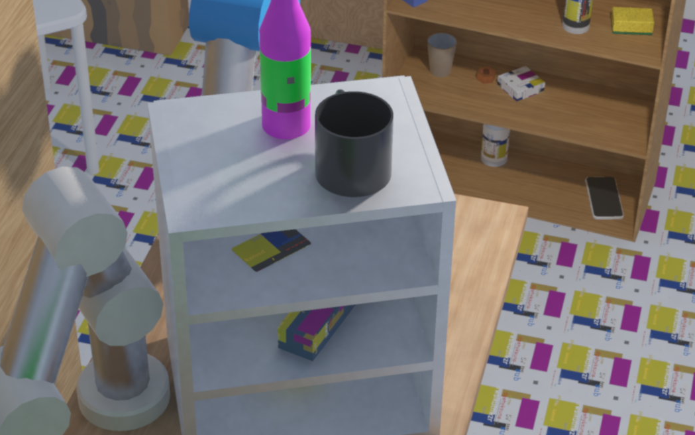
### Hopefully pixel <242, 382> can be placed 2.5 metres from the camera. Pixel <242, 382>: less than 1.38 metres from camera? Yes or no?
no

